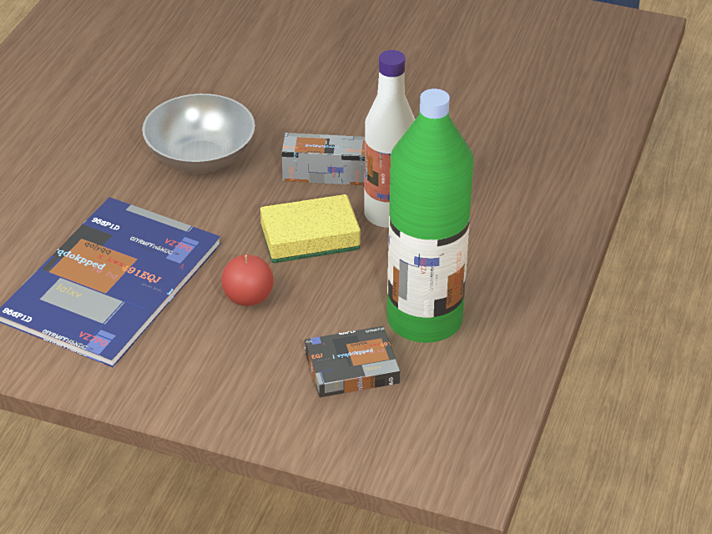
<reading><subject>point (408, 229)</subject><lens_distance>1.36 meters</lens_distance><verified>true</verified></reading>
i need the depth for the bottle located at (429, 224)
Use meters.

1.35 meters

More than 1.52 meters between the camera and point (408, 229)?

nope

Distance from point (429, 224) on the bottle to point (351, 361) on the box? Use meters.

0.14 meters

